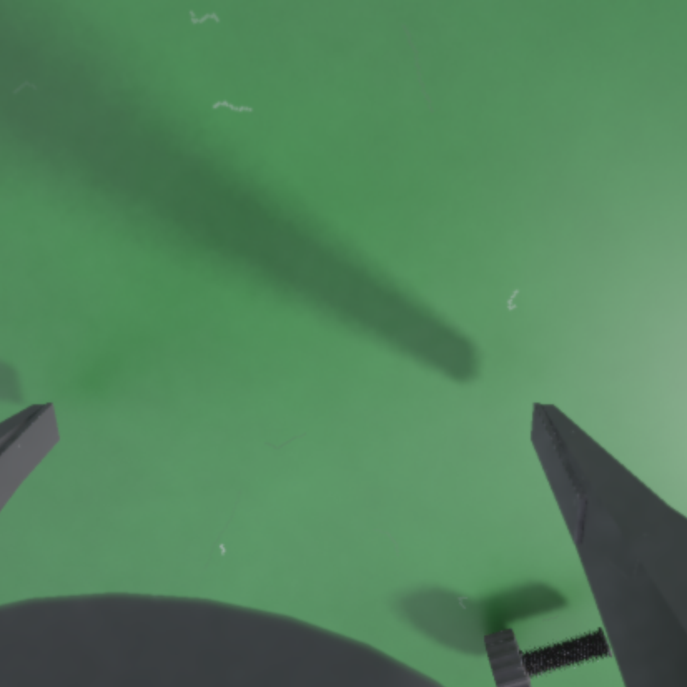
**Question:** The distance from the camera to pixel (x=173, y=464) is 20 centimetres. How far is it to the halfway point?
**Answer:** 10 centimetres

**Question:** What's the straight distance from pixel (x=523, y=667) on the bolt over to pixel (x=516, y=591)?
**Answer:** 2 centimetres

